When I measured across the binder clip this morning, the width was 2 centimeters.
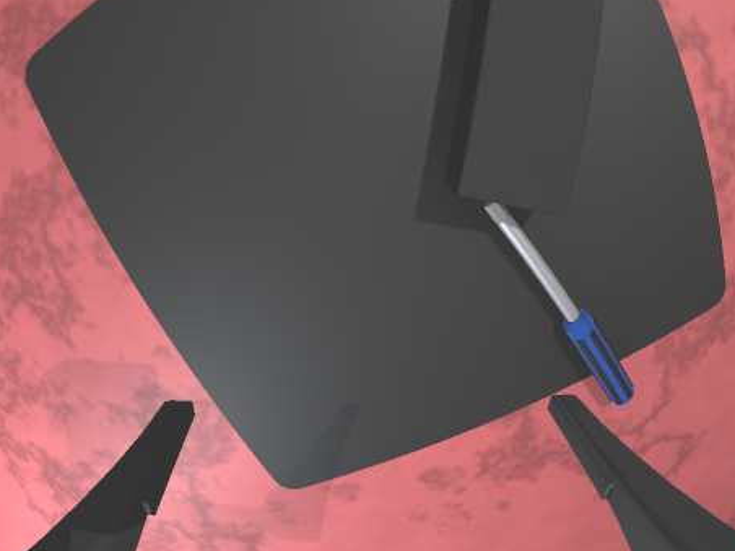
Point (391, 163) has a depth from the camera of 19.8 centimeters.
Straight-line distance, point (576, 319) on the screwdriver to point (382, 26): 16.4 centimeters.
